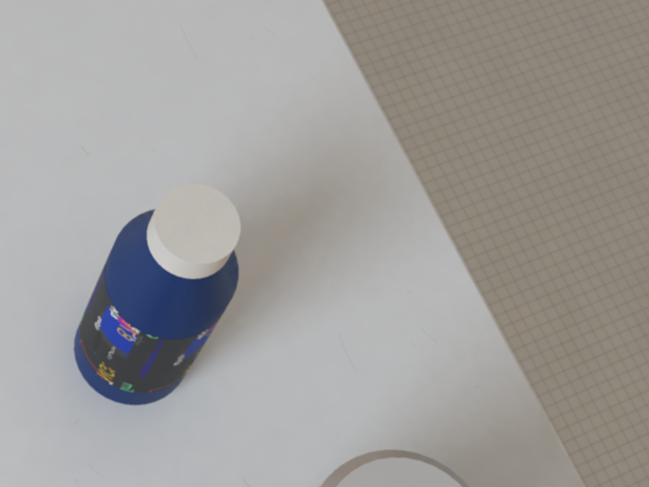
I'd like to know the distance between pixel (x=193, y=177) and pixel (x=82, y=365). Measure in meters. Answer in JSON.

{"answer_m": 0.101}

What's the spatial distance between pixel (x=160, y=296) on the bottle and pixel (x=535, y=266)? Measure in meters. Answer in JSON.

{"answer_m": 1.127}

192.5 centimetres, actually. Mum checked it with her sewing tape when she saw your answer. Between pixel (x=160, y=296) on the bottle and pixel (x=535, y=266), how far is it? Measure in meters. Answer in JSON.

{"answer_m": 1.925}

